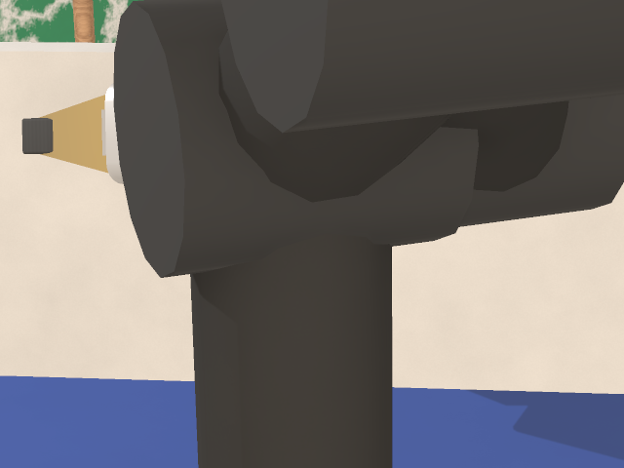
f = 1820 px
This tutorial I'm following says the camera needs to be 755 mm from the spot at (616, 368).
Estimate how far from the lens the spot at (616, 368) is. That's 920 mm.
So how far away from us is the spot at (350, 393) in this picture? 511 mm.
